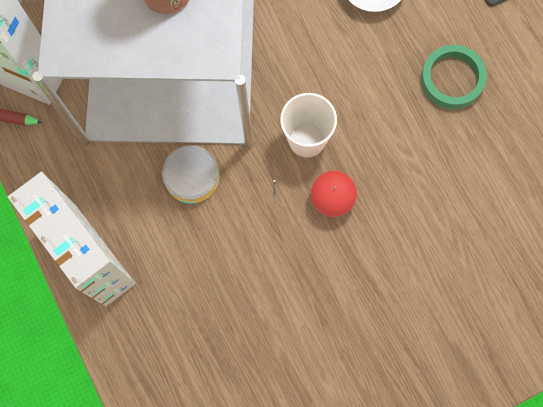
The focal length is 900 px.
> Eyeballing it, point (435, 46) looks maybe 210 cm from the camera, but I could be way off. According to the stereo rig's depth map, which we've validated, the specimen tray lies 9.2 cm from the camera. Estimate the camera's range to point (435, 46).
143.9 cm
